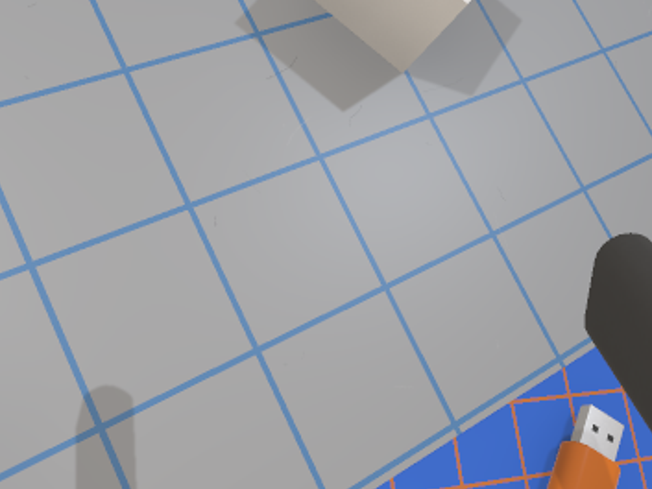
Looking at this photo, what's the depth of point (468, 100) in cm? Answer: about 23 centimetres
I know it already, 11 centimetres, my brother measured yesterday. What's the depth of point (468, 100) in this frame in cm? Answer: 11 centimetres
